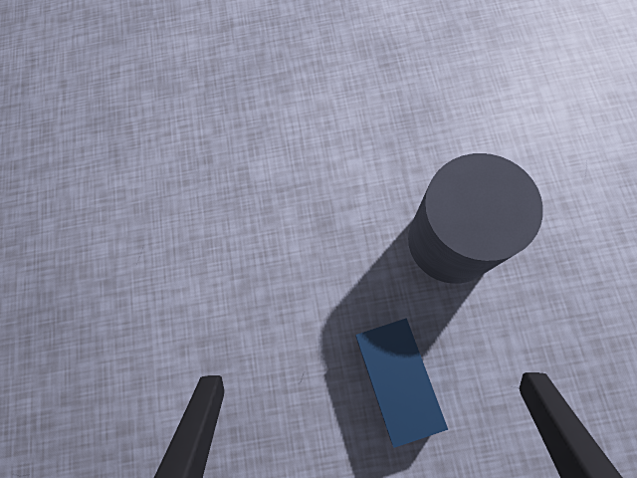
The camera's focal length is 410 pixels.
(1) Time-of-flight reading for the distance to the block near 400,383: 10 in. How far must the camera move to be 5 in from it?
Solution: It works out to 5 in.
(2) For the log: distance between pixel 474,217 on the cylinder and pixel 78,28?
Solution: The Euclidean distance from pixel 474,217 on the cylinder to pixel 78,28 measures 15.3 in.
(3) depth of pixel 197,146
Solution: Pixel 197,146 is at a depth of 13.3 in.
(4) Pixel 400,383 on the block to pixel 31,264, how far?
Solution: In the real scene, pixel 400,383 on the block and pixel 31,264 are separated by 11.4 in, point to point.
